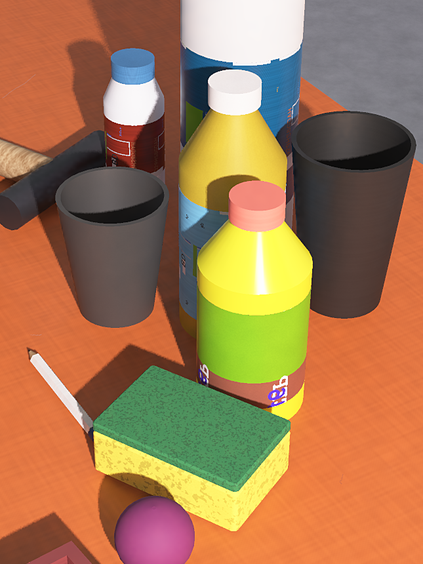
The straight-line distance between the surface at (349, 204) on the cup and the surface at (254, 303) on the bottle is 11.2 cm.
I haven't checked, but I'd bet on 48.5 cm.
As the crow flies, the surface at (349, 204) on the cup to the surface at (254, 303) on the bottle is 11.2 cm.
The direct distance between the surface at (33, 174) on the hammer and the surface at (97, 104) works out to 15.9 cm.
